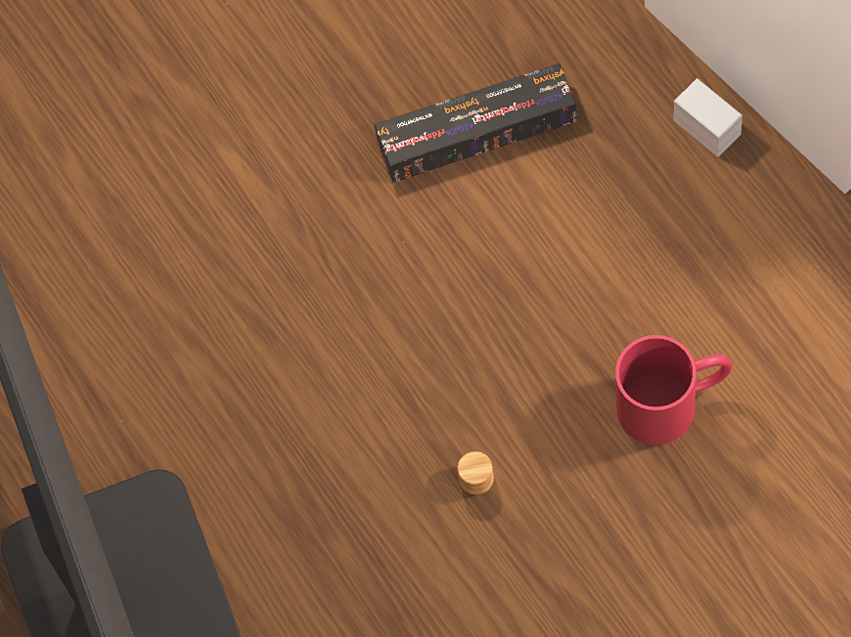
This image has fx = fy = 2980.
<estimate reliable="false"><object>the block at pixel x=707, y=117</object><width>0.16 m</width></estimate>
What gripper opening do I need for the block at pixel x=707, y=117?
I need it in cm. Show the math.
Distance from the camera ≈ 274.9 cm
Edge pixels: (693, 135), (722, 99)
Apparent size = sqrt((722 - 693)^2 + (135 - 99)^2) = 46 px
Real size = distance from the camera * apparent size / focal length = 274.9 * 46 / 2980 = 4.2 cm
